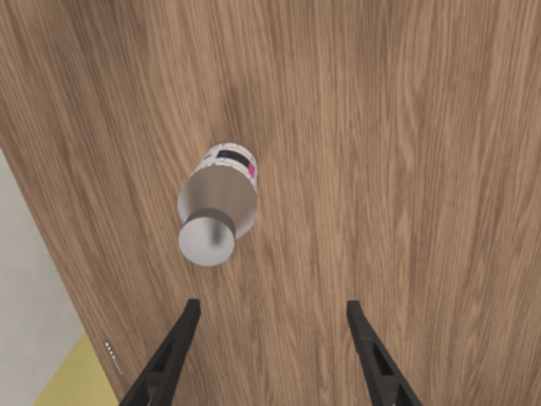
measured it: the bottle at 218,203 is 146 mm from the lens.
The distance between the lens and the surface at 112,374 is 329 mm.
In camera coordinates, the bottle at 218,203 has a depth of 146 mm.
